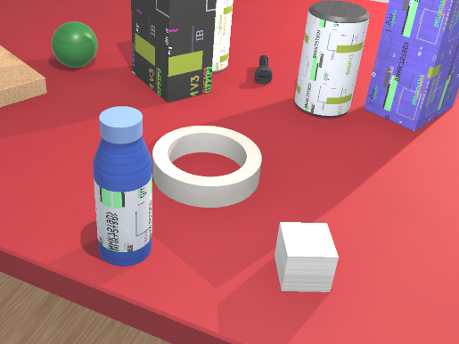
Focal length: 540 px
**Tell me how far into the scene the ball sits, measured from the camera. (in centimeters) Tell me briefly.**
Estimated at 69.4 centimeters.

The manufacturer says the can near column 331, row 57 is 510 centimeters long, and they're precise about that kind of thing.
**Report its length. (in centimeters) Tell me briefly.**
I think there's been a mix-up: it looks like 13.2 centimeters, not 510 centimeters.

